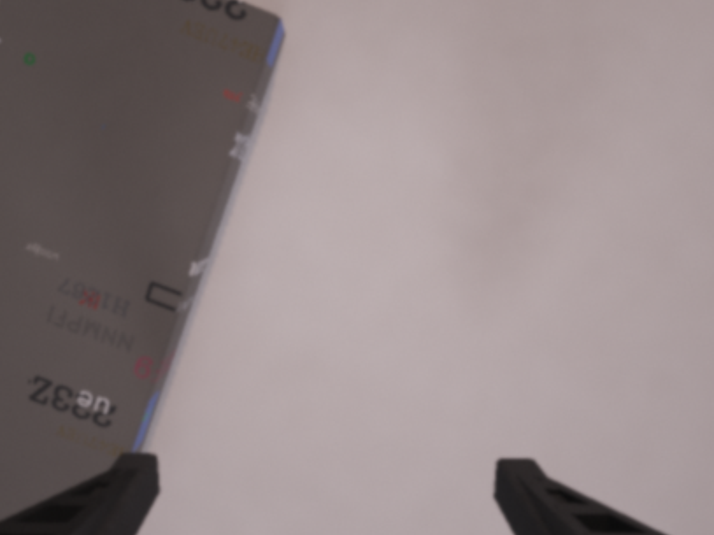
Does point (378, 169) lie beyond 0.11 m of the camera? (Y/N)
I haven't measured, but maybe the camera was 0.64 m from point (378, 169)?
Y

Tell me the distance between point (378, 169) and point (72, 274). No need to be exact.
0.1 m

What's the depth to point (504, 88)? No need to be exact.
0.14 m

